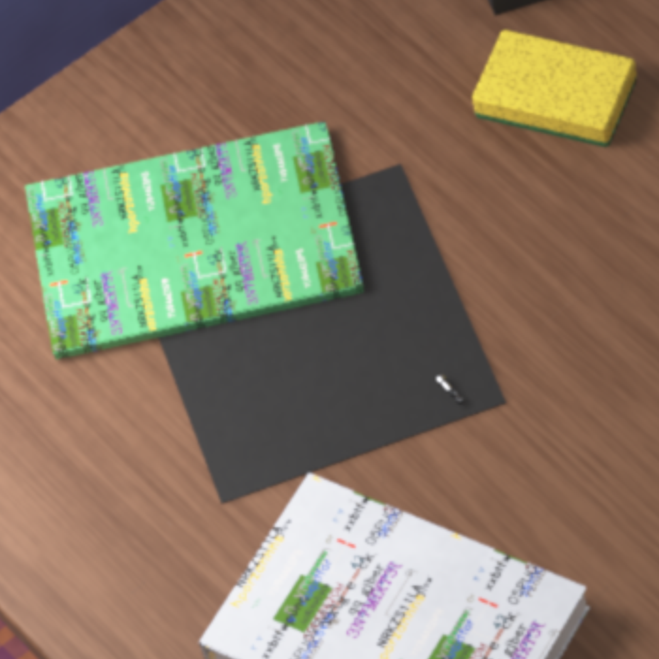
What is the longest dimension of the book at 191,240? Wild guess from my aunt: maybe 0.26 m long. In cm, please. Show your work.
Depth: about 267.0 cm
Edges: (39, 272), (343, 206)
Apparent size = sqrt((343 - 39)^2 + (272 - 206)^2) = 311 px
Focal length: about 3370 px
Real size = depth * apparent size / focal length = 267.0 * 311 / 3370 = 24.6 cm
